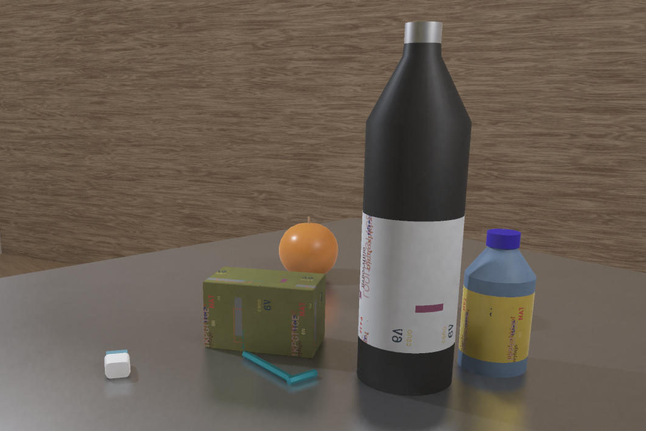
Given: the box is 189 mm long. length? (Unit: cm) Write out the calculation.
True size = 18.9 cm (from the question)
Answer: 18.9 cm
